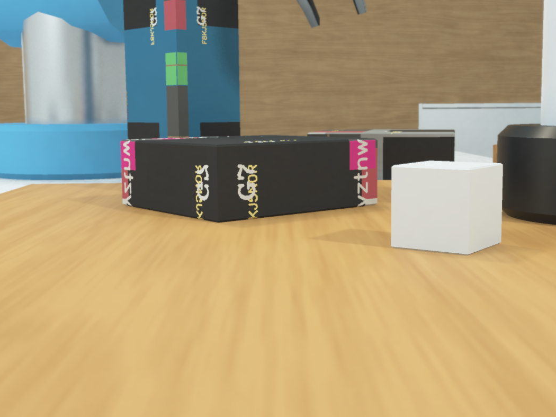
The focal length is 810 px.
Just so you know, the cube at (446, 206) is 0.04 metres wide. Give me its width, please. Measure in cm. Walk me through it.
Physical span = 4.0 cm (from the question)
So the width is 4.0 cm.
